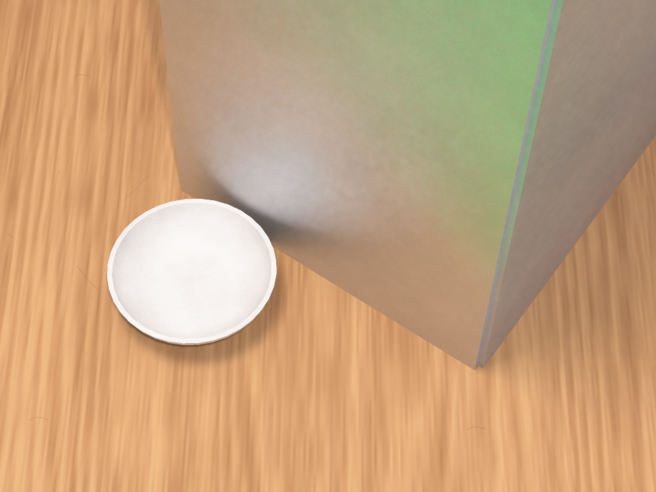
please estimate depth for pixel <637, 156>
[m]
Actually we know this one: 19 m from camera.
It looks closer to 1.014 m, so I'd double-check that 19 m.

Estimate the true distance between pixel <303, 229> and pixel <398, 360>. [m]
0.099 m

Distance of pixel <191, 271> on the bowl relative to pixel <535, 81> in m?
0.334 m

